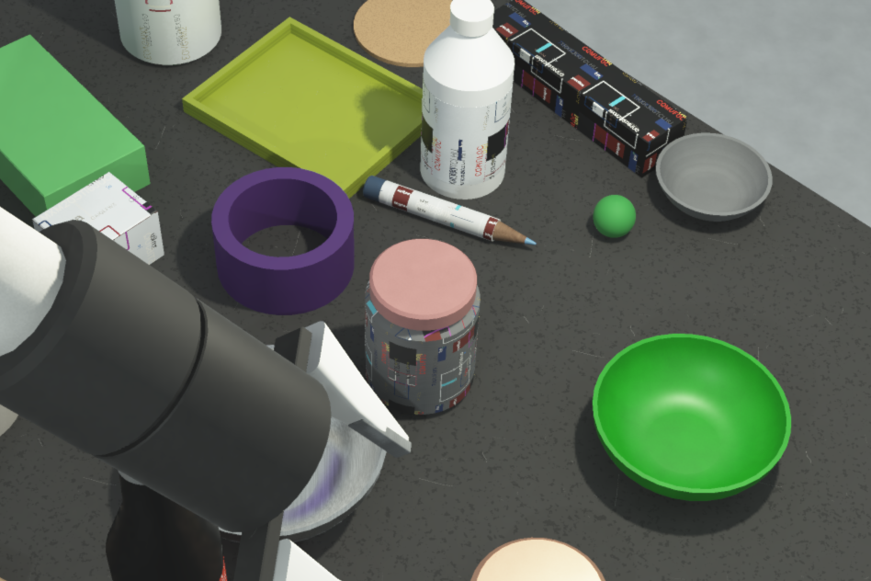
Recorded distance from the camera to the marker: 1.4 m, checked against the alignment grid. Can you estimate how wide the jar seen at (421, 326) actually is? About 0.086 m.
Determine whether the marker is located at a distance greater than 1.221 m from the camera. Yes.
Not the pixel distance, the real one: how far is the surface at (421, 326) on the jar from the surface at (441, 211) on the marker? About 0.232 m.
